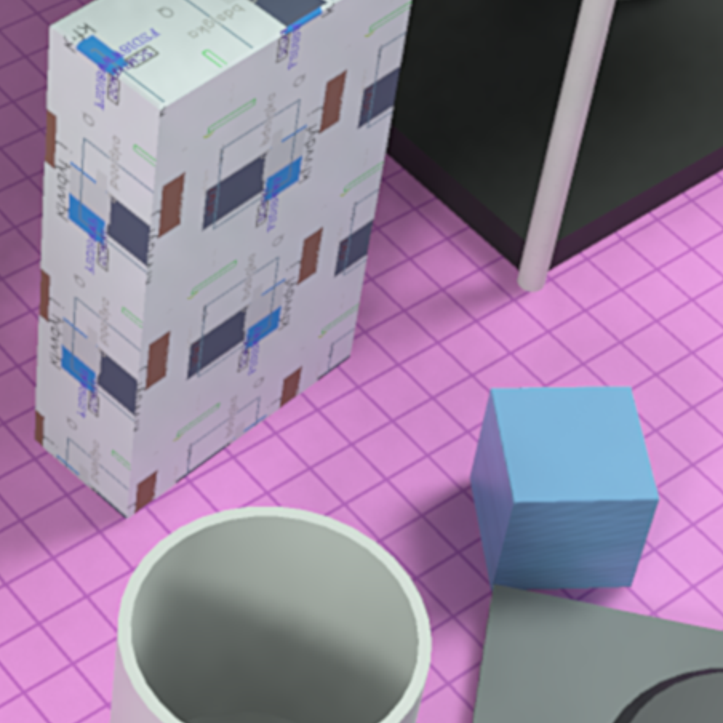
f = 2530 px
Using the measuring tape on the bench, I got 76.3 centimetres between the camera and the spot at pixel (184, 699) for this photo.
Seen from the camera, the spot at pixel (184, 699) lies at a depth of 76.3 centimetres.
